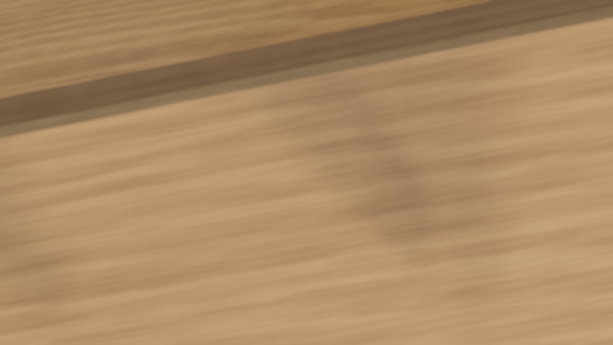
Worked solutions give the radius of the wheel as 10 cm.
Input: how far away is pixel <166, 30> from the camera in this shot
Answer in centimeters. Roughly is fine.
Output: roughly 111 cm
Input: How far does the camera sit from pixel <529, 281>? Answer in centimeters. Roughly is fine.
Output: roughly 19 cm
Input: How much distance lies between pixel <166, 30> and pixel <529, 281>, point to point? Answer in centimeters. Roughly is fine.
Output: roughly 98 cm
